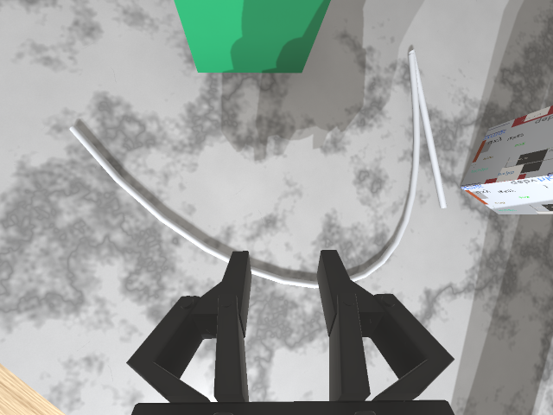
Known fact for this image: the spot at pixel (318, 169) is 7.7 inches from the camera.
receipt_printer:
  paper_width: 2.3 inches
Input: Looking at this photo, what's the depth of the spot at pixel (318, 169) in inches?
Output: 7.7
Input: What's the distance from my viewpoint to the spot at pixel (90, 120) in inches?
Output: 6.6
